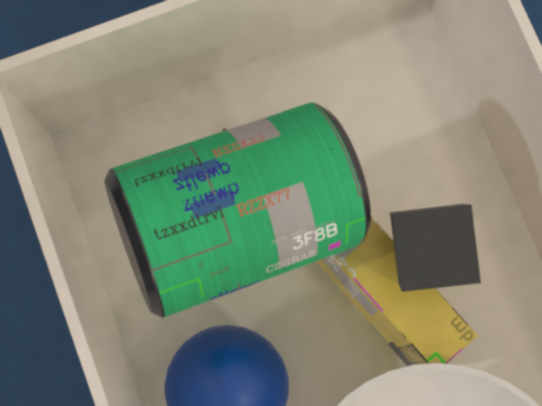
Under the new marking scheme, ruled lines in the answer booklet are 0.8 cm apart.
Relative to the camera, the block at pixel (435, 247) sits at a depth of 43.3 cm.
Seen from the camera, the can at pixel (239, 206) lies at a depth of 40.5 cm.
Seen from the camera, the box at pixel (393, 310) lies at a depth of 47 cm.
